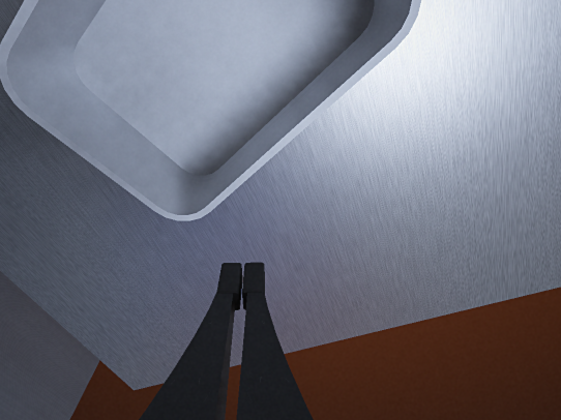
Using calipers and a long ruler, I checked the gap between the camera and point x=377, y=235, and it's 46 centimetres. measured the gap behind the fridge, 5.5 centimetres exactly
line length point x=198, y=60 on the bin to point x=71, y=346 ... 75.2 centimetres.
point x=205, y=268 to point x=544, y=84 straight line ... 49.7 centimetres.
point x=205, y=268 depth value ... 48.5 centimetres.
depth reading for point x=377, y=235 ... 46 centimetres.
